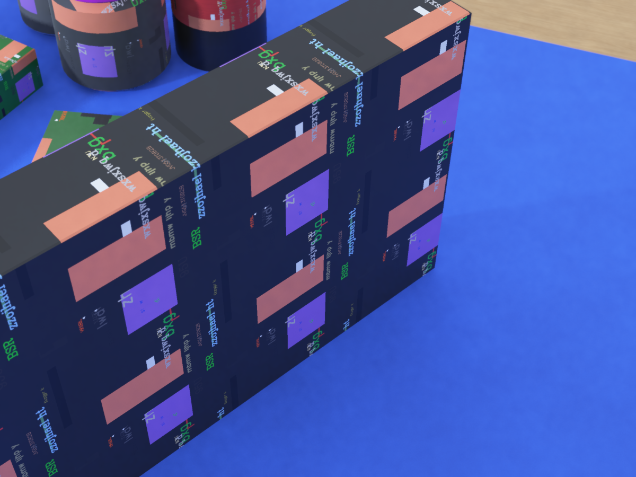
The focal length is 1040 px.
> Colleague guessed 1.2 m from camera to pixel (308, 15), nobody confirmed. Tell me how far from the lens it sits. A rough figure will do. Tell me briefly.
0.89 m or so.
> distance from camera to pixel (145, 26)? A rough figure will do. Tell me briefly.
Approximately 0.78 m.
